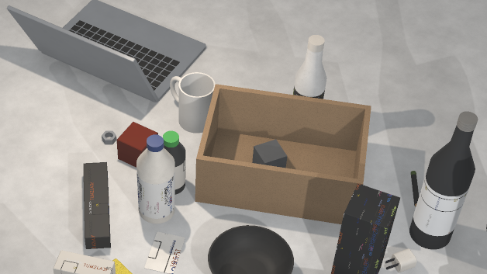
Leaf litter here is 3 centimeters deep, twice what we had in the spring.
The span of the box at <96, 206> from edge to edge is 5 centimeters.
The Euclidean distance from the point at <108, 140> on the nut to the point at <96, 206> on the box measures 19 centimeters.
